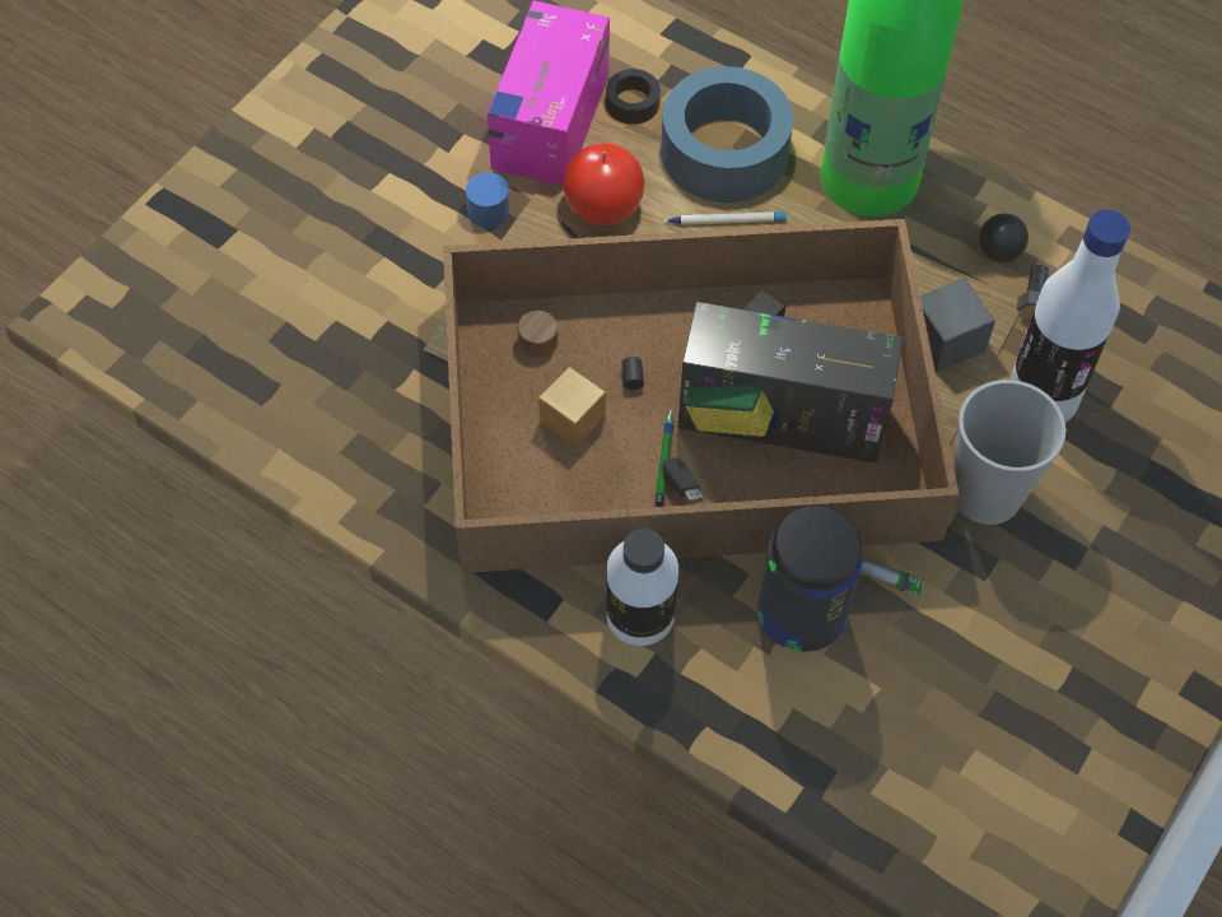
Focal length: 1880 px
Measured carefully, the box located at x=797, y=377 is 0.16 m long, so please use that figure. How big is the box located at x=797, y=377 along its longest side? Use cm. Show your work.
Real size ≈ 16.0 cm (as stated)
There's nothing to calculate: the length is 16.0 cm.
